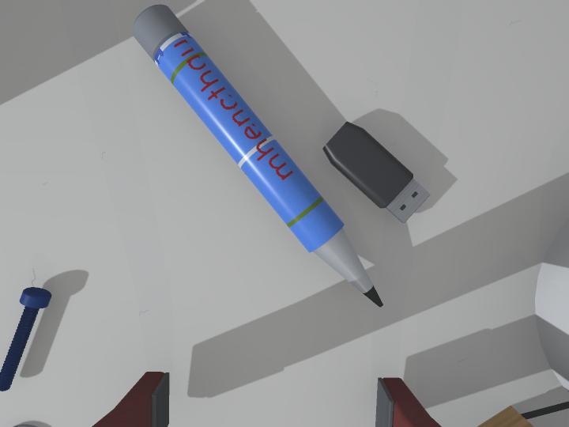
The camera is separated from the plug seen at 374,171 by 13.8cm.
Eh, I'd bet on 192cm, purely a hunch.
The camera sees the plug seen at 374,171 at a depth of 13.8cm.
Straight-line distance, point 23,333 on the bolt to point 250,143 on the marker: 10.9cm.
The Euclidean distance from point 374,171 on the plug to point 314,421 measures 9.7cm.
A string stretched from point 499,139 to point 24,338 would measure 19.2cm.
